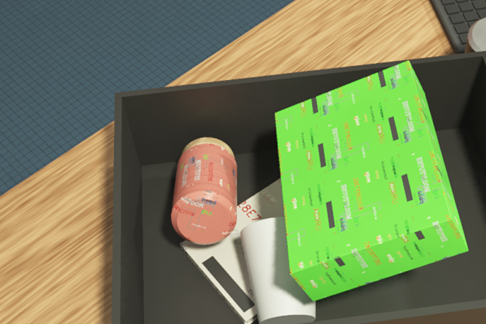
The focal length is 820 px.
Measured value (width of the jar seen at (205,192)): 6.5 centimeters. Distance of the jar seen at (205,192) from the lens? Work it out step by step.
True size ≈ 6.5 cm (given)
Edge pixels: (174, 191), (236, 191)
Size in pixels = 236 − 174 = 62 px
Distance from the camera = focal length × true size / size in pixels = 820 × 6.5 / 62 = 86.0 cm
